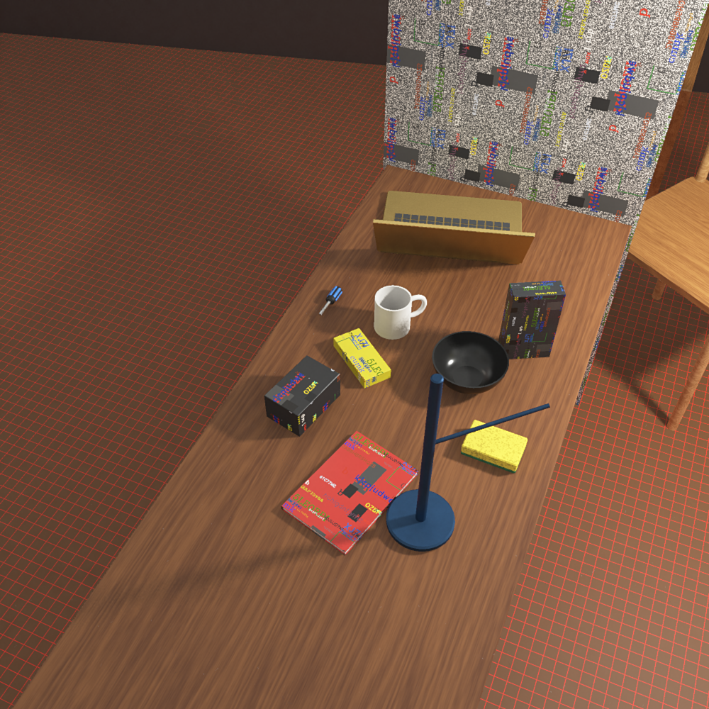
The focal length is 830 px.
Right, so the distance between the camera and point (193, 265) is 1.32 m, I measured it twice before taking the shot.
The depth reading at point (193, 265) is 1.32 m.
